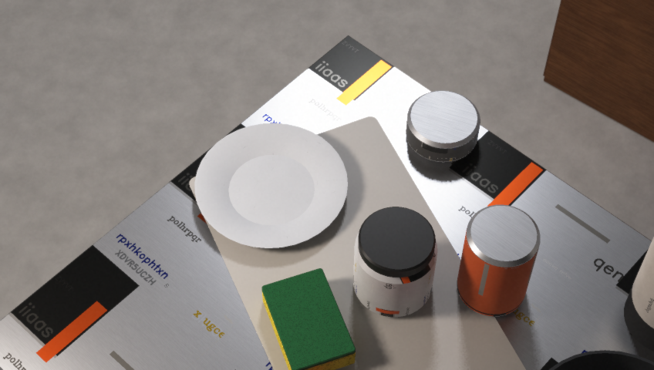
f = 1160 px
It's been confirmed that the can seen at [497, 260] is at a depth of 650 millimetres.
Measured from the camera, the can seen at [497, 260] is 650 millimetres away.
